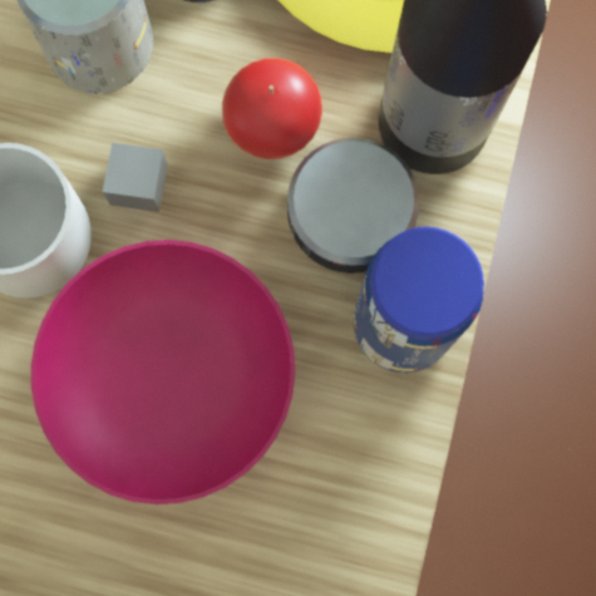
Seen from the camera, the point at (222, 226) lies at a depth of 31.6 inches.
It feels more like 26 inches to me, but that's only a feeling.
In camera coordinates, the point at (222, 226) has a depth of 31.6 inches.
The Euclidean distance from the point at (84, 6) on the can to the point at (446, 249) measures 10.3 inches.
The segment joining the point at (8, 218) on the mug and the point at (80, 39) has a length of 5.6 inches.
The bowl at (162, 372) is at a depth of 30.7 inches.
